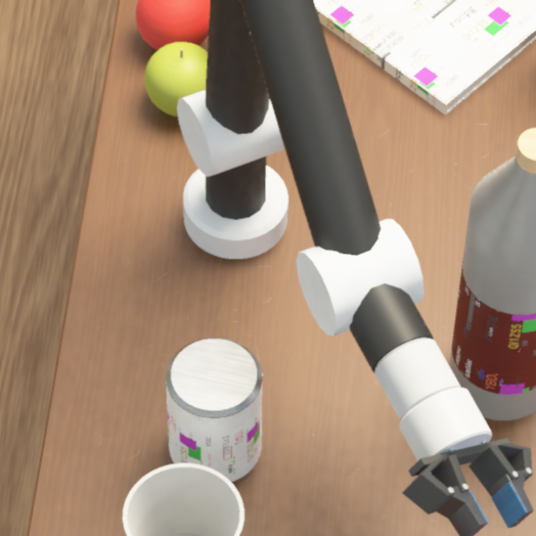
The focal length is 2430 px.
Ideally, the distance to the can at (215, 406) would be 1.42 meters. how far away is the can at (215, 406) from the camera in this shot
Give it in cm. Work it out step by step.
Actual span ≈ 7.1 cm
Edges: (168, 409), (261, 409)
Span in pixels = 261 - 168 = 93 px
Distance = focal length × actual span / span in pixels = 2430 × 7.1 / 93 = 185.5 cm
